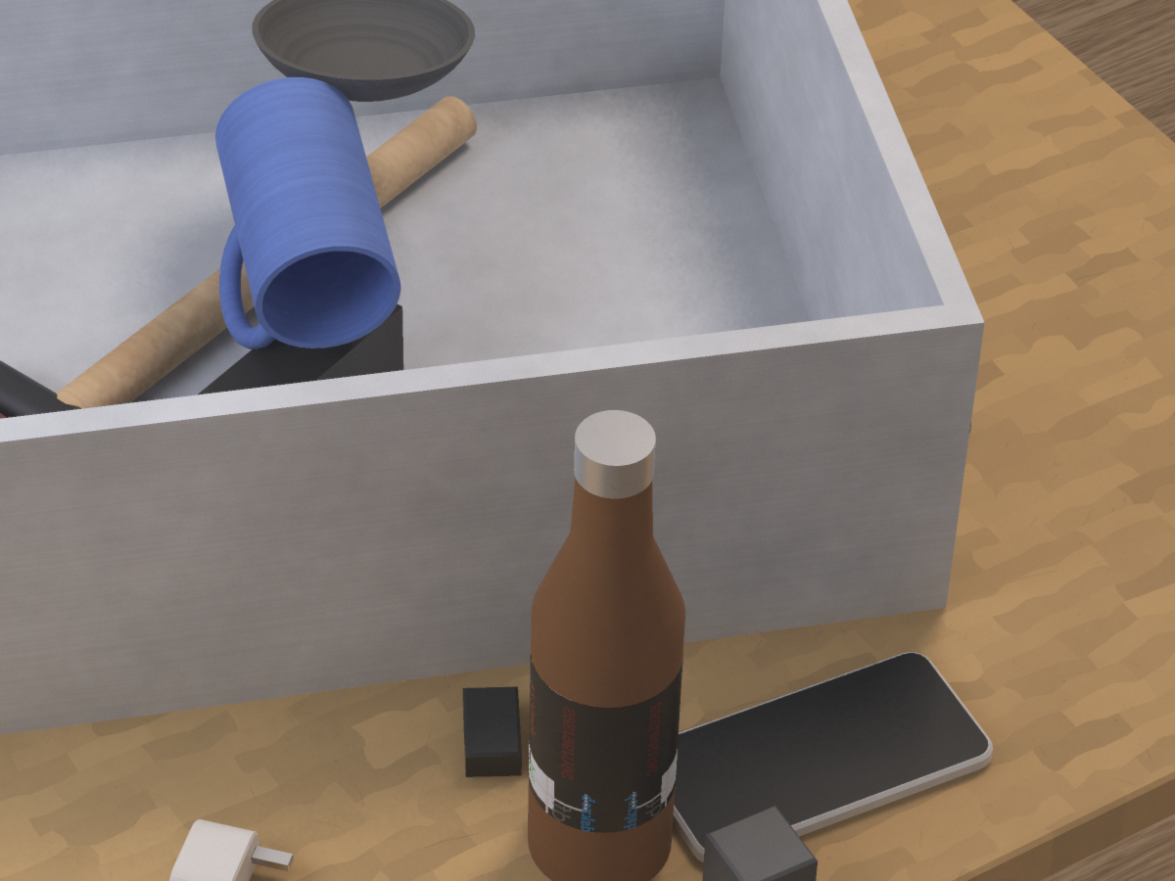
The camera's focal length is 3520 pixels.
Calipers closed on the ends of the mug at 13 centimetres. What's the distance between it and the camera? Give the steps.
True size ≈ 13.0 cm (given)
Edge pixels: (304, 77), (311, 348)
Size in pixels = sqrt((311 - 304)^2 + (348 - 77)^2) = 271 px
Distance from the camera = focal length * true size / size in pixels = 3520 * 13.0 / 271 = 168.9 cm
